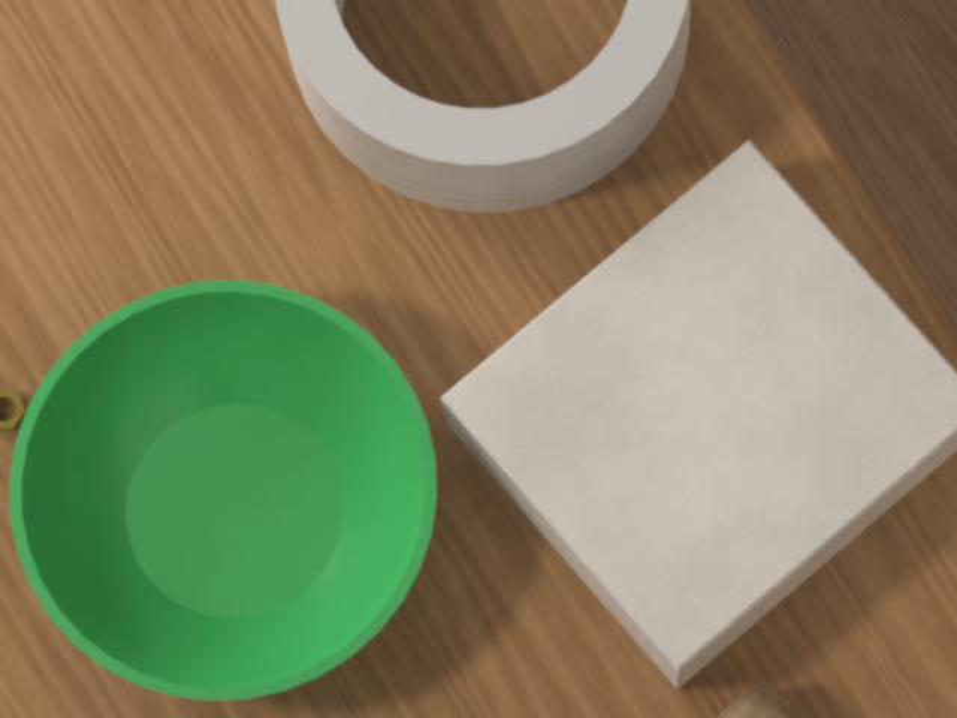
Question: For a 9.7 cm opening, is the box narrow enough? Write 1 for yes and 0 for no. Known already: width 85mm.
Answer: 1

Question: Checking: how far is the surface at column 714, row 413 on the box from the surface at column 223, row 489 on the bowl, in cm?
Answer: Straight line: 10.5 cm.

